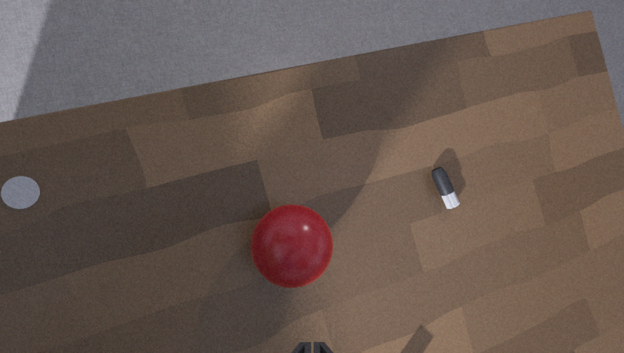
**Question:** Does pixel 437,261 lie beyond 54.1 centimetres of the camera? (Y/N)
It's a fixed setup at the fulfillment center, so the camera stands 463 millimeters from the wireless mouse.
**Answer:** N.

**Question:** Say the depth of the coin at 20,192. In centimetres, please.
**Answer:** Roughly 29 centimetres.

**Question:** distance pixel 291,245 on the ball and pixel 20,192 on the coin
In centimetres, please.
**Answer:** Roughly 20.7 centimetres.

